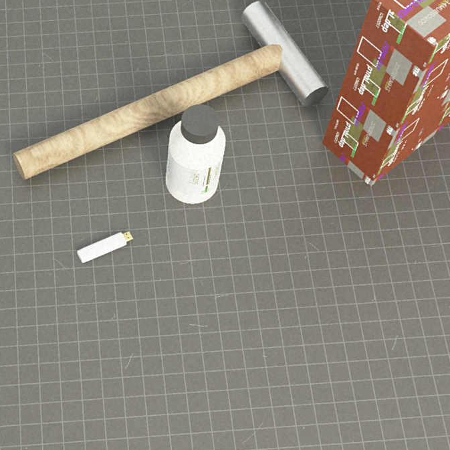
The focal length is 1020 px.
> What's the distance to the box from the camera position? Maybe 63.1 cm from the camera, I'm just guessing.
It's 73 cm away.
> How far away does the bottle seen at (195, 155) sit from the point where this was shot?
Around 82.2 cm.
